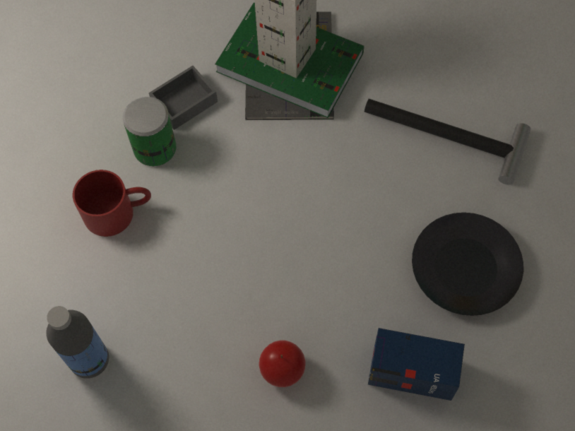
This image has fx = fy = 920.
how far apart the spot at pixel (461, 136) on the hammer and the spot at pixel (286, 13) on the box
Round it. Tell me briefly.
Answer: About 0.4 meters, straight-line.
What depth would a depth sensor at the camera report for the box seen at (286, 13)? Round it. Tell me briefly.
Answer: Somewhere near 1.5 meters.
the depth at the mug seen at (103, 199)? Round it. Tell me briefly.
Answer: 1.5 meters.
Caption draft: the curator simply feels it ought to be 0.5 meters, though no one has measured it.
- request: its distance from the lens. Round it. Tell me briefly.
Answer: Roughly 1.5 meters.
